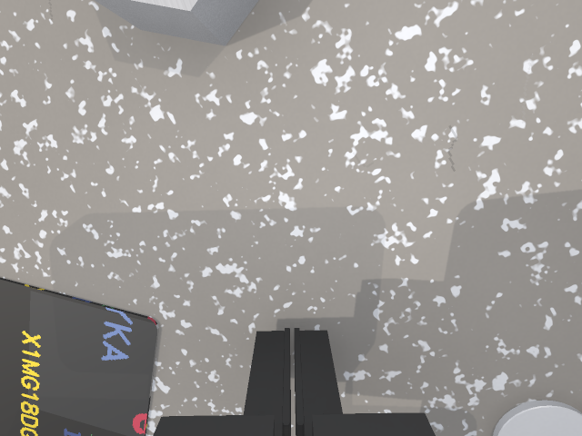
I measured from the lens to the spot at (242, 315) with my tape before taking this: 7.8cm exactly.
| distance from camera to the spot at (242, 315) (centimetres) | 7.8 |
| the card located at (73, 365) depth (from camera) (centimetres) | 8.6 |
